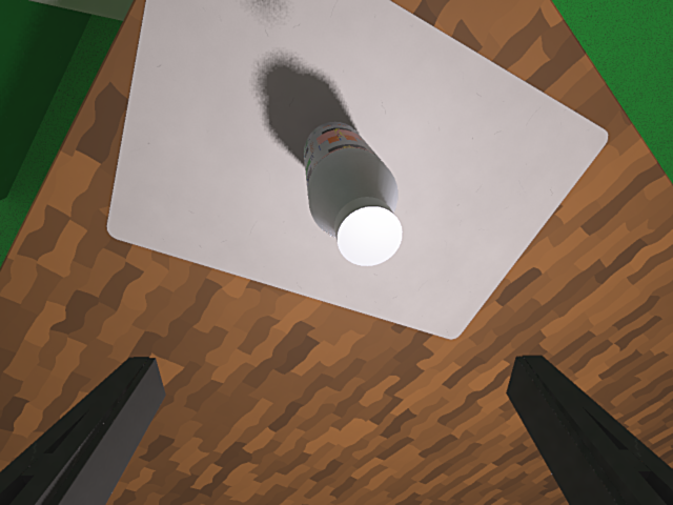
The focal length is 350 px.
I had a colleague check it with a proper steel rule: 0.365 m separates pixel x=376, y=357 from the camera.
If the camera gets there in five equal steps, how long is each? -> 0.073 m
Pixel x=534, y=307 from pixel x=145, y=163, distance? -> approximately 0.371 m
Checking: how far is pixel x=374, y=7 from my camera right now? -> approximately 0.217 m
